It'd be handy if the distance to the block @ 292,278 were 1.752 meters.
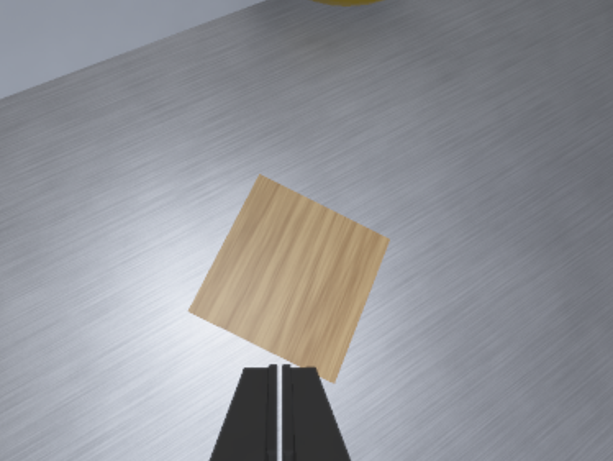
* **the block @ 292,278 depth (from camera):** 0.13 meters.
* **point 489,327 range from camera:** 0.188 meters.
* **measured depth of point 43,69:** 0.171 meters.
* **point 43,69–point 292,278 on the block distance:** 0.138 meters.
